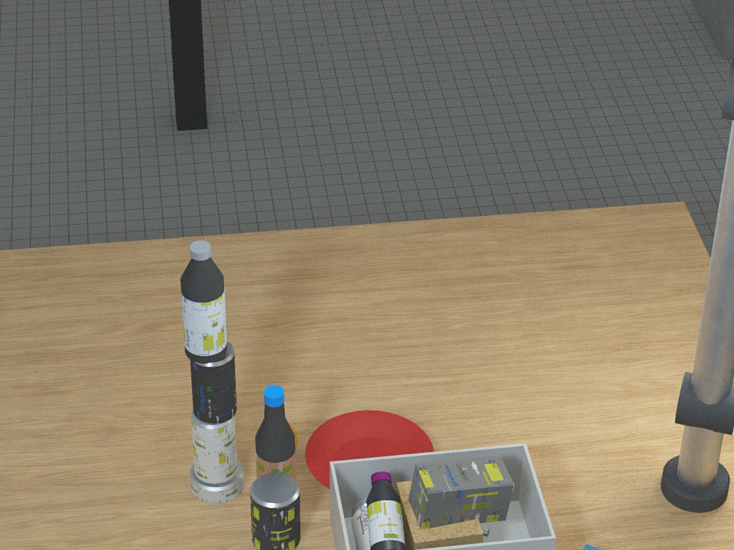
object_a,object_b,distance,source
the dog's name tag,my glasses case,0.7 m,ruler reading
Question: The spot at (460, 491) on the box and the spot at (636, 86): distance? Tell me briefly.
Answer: The distance is about 2.84 m.

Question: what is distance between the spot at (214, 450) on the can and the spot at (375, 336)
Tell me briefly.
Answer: Looks like 0.49 m.

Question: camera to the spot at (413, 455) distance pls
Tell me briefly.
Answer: Depth: 2.78 m.

